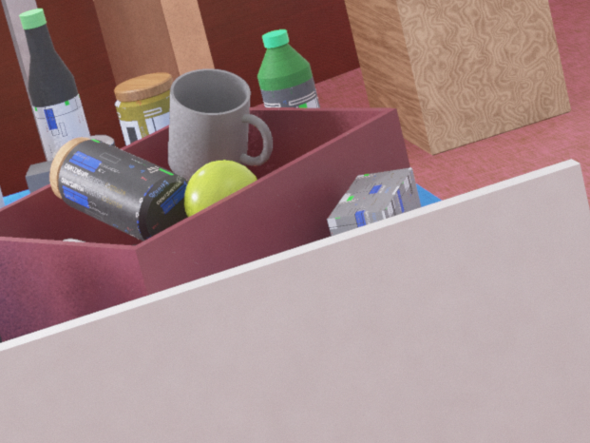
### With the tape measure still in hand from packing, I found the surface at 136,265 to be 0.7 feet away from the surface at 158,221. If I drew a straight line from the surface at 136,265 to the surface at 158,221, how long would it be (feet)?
0.7

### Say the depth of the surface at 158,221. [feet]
10.3

